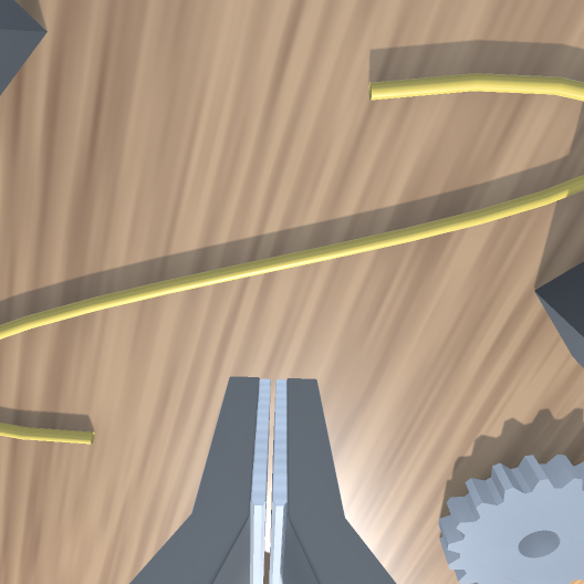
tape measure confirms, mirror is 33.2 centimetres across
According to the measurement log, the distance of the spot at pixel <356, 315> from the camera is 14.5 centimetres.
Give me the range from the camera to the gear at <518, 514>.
approximately 17.1 centimetres
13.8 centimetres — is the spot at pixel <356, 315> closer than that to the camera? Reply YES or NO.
NO
